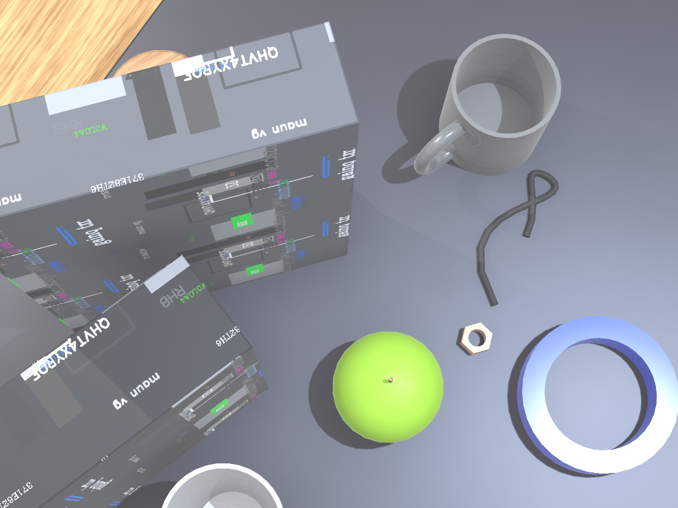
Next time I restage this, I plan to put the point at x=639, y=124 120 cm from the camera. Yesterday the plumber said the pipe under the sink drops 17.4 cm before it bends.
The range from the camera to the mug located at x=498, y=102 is 91 cm.
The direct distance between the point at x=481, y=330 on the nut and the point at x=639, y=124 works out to 19.5 cm.
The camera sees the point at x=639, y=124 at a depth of 91.2 cm.
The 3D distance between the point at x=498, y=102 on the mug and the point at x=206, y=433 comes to 31.6 cm.
